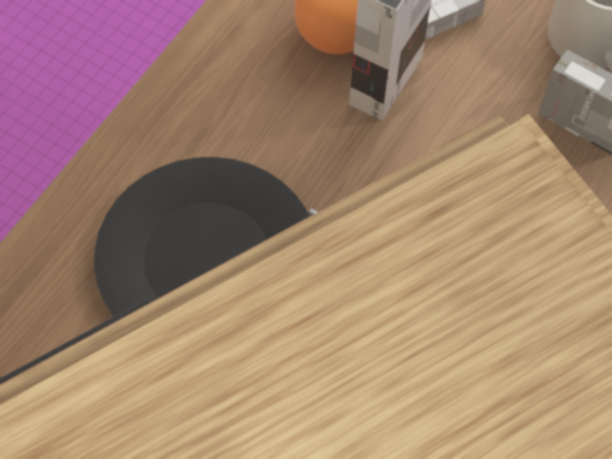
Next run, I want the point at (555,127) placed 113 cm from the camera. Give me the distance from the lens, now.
~119.1 cm
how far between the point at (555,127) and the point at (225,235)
~33.3 cm
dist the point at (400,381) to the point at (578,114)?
~66.5 cm
